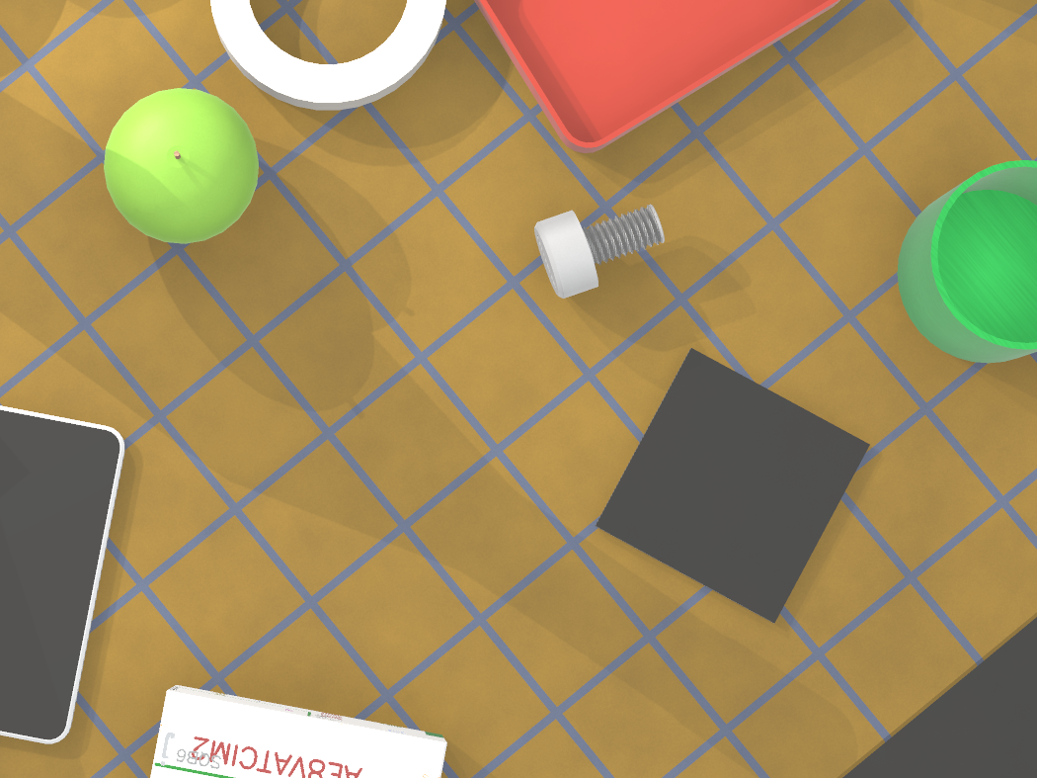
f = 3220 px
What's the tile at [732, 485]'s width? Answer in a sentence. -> The width across the tile at [732, 485] works out to 0.1 m.
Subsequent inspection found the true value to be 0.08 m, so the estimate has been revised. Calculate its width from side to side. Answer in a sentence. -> Width-wise, the tile at [732, 485] comes in at 0.08 m.
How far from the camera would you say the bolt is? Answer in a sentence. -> The depth of the bolt is 1.26 m.
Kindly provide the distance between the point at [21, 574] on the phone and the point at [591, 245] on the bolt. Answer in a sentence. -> A straight line from the point at [21, 574] on the phone to the point at [591, 245] on the bolt would be 0.26 m long.
